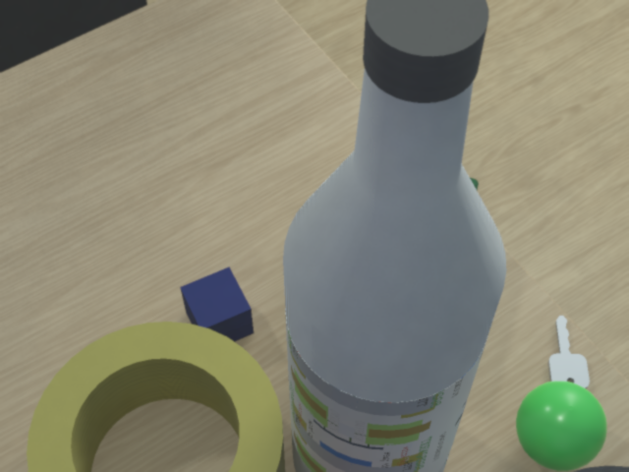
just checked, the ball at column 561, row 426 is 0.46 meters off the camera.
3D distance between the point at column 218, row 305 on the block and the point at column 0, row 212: 0.15 meters
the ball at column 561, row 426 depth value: 0.46 meters
